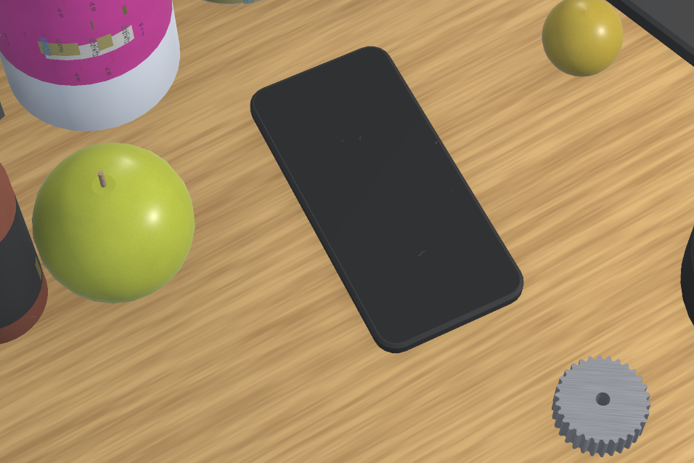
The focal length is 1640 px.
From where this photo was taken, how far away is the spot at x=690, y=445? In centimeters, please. Approx. 72.5cm.
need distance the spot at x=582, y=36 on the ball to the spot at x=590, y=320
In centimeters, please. Approx. 13.9cm.
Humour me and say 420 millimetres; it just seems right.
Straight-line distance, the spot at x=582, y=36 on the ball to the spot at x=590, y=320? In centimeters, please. Approx. 13.9cm.
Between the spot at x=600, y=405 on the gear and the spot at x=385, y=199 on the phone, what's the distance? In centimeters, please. Approx. 14.3cm.
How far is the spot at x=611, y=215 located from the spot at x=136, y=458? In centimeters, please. Approx. 25.1cm.
